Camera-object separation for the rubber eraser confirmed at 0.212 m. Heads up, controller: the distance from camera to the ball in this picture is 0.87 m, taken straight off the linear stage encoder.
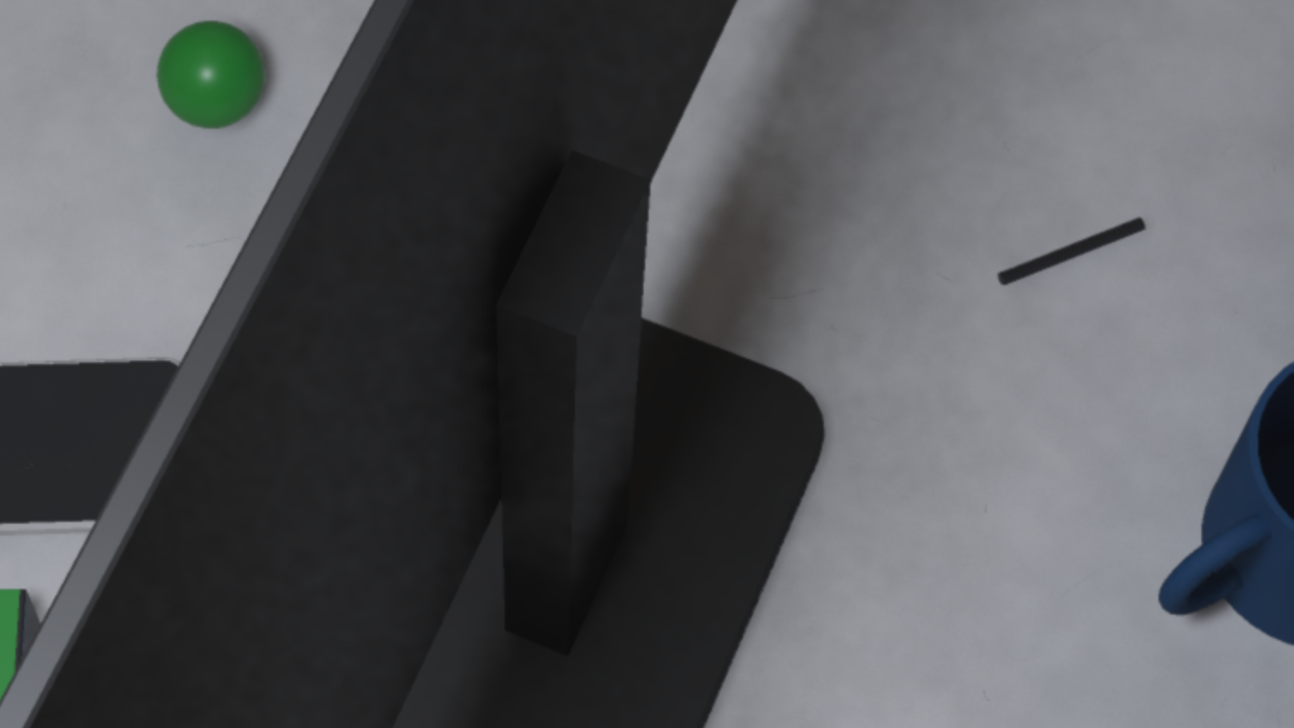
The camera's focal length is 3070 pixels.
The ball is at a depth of 0.87 m.
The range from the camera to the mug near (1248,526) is 0.773 m.
